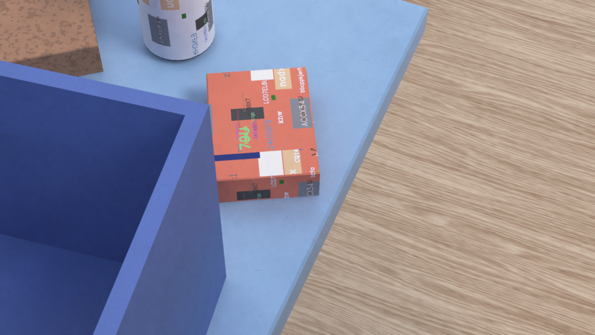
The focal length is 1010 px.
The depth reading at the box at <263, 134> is 664 millimeters.
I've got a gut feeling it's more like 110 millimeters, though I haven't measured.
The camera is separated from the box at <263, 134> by 664 millimeters.
